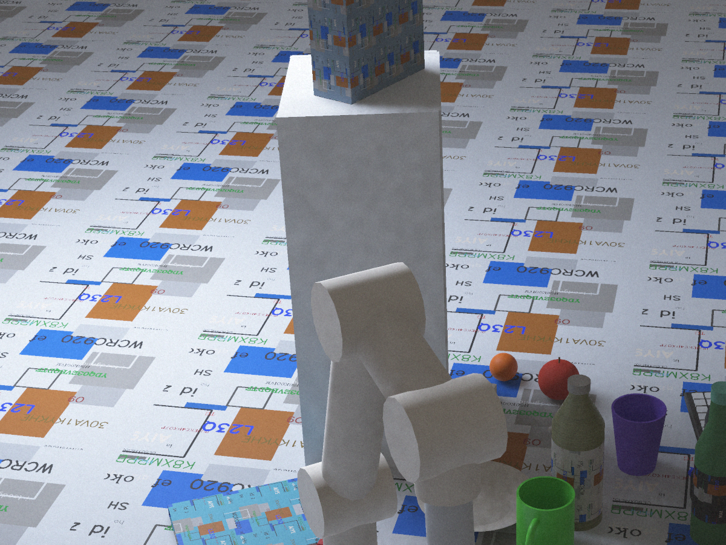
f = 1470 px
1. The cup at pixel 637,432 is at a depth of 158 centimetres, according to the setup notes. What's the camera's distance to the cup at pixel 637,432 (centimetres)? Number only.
158
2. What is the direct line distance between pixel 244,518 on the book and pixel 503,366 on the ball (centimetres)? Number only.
40
